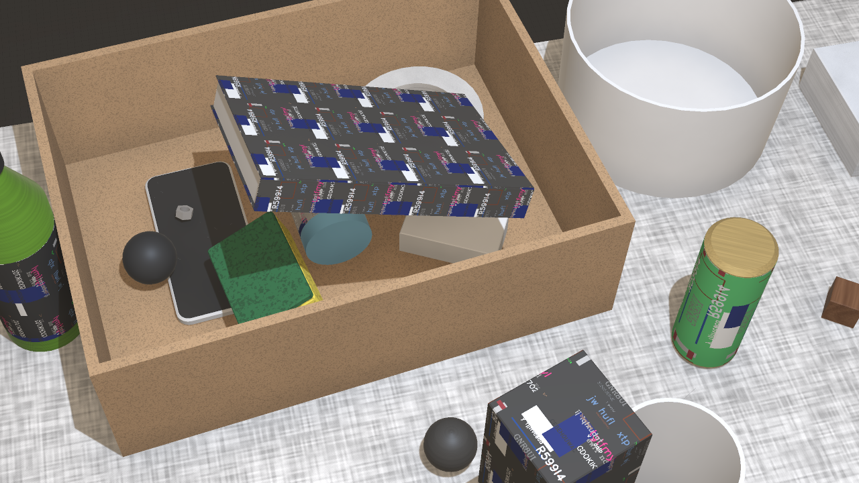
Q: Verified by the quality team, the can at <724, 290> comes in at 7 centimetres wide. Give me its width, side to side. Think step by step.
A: Physical size ≈ 7.0 cm (from the question)
So the width is 7.0 cm.
